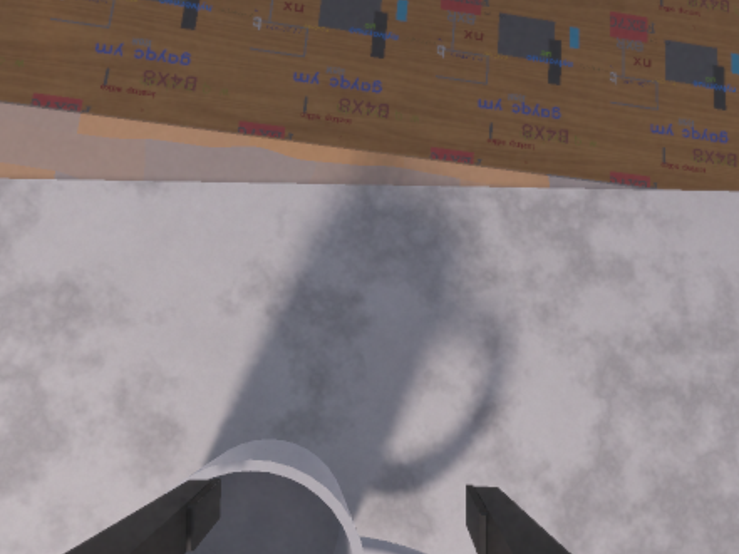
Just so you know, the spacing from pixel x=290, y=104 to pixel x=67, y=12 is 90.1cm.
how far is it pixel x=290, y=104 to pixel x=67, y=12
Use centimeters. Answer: 90.1cm
